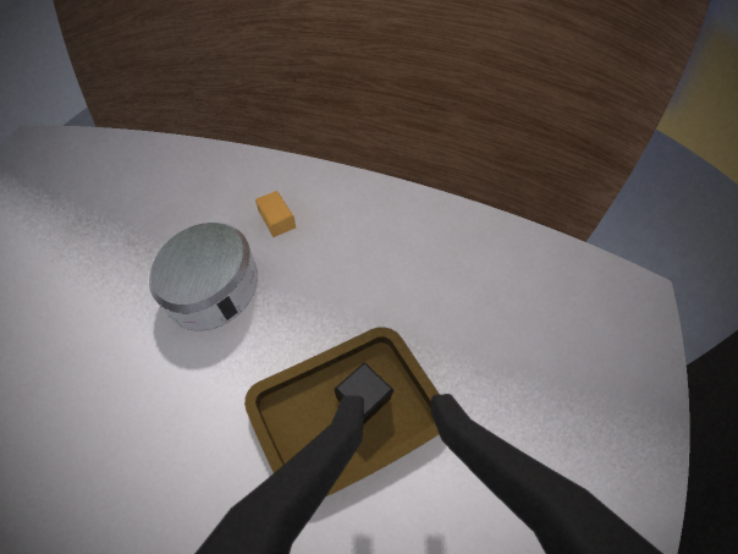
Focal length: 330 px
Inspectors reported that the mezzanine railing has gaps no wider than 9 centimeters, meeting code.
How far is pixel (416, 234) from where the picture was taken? 29.2 centimeters
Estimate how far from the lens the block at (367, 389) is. 18.2 centimeters
